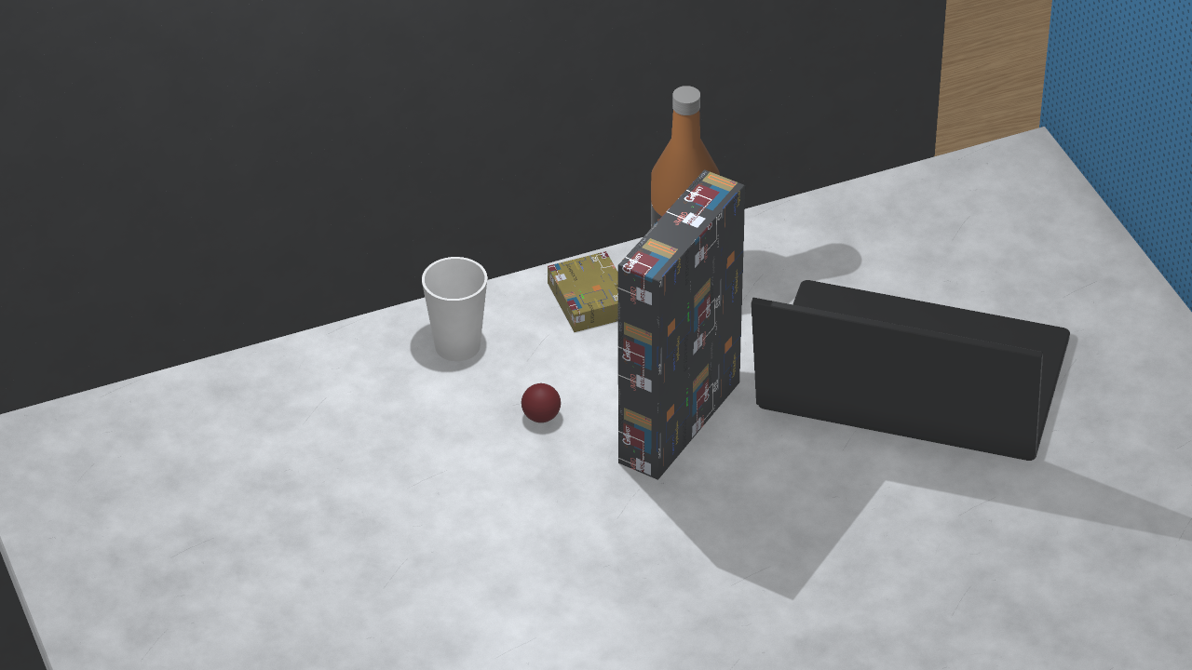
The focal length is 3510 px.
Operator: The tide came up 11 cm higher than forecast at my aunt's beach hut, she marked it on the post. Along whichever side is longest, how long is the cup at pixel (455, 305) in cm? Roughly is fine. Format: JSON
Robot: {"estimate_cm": 12}
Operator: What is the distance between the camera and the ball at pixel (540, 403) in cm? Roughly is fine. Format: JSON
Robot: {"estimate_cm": 384}
